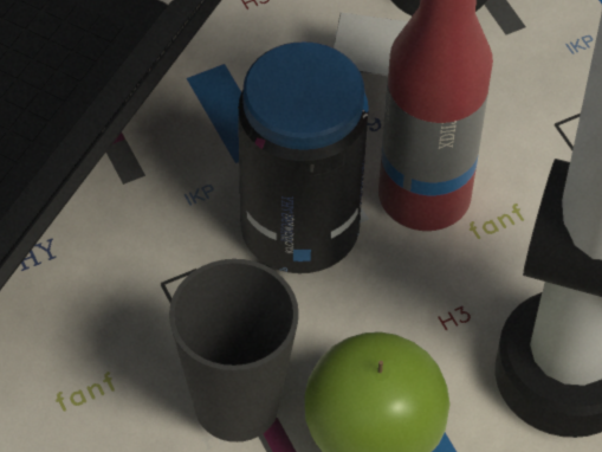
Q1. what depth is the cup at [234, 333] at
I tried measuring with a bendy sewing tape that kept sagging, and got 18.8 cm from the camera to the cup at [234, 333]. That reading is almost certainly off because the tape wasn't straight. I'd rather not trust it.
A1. Its depth is about 112.6 cm.

